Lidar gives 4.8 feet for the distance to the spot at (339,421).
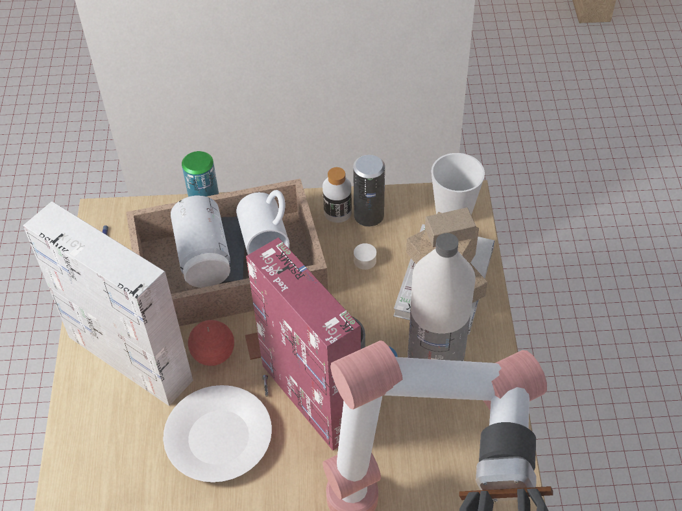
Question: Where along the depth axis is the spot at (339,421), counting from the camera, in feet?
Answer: 4.8 feet

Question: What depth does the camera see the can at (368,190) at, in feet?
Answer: roughly 5.6 feet

